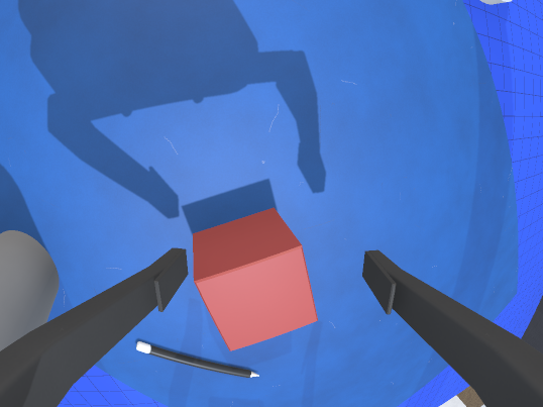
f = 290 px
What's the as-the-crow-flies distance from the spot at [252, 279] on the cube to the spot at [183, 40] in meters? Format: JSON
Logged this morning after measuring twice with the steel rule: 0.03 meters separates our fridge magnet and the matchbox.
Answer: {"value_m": 0.119}
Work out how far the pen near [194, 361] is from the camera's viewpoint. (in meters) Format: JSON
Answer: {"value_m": 0.187}
